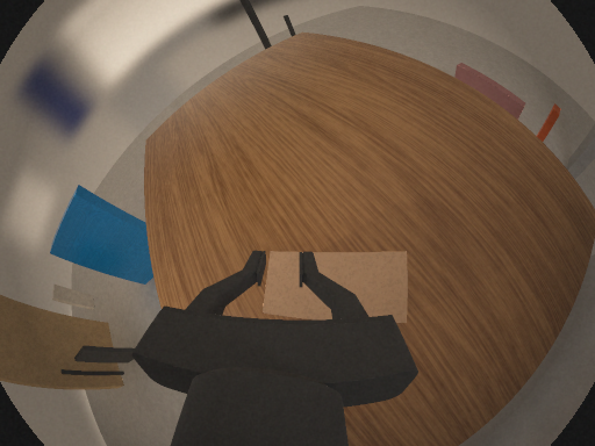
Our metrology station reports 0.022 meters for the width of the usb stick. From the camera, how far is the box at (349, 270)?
0.227 meters
